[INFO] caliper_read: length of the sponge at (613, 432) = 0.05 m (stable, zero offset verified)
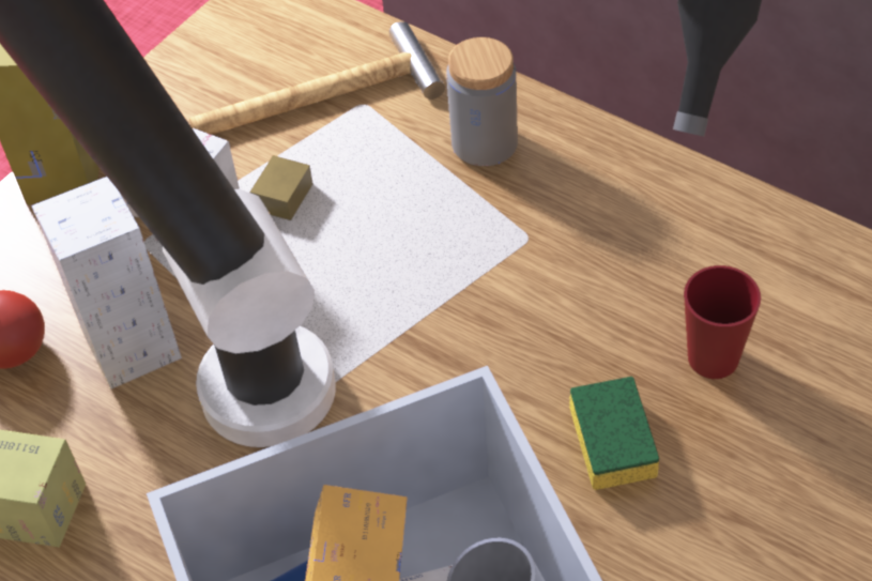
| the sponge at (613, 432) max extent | 0.05 m |
